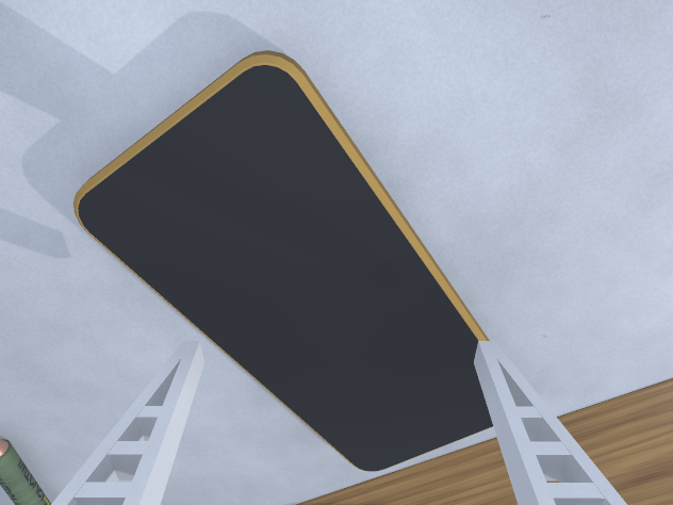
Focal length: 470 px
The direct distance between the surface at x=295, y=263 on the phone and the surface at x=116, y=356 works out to 8 cm.
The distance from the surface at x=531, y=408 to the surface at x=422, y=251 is 5 cm.
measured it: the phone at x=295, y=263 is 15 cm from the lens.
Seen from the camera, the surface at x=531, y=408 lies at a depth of 13 cm.
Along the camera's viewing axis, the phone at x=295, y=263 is 15 cm out.
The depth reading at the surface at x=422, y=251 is 15 cm.
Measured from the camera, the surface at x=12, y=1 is 12 cm away.
